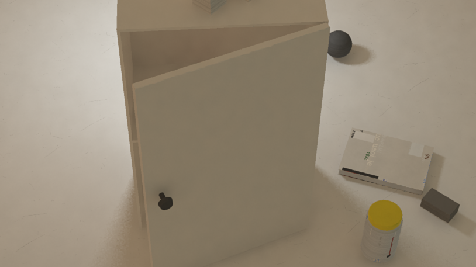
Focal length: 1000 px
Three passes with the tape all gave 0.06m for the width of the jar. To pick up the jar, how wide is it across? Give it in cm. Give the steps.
Real size: about 6.0 cm (given)
There's nothing to calculate: the width is 6.0 cm.
